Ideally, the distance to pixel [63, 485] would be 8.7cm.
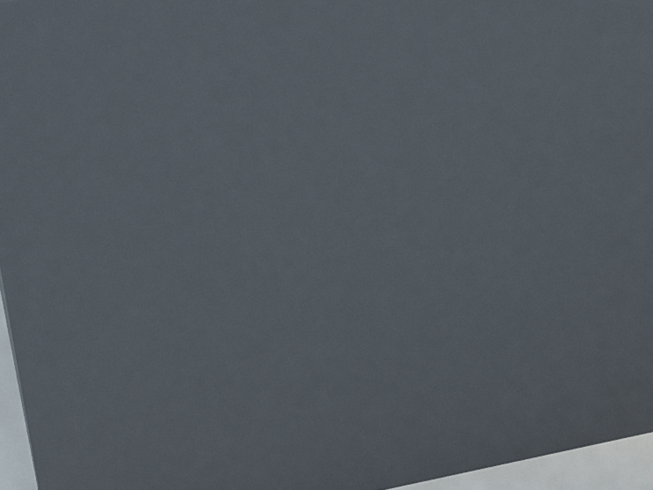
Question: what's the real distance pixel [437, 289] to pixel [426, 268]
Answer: It comes to 0.8cm.

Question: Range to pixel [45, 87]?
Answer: Maybe 29.3cm.

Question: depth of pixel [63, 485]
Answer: Estimated at 38.2cm.

